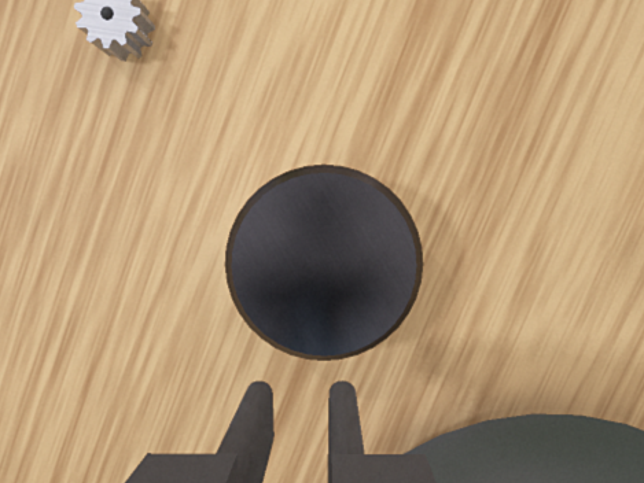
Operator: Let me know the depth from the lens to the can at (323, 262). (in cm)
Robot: 14.2
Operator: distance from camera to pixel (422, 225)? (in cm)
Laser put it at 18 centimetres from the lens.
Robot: 18
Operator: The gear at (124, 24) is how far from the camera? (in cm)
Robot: 15.8
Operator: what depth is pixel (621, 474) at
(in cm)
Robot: 17.8
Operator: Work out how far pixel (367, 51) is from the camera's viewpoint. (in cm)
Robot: 17.3
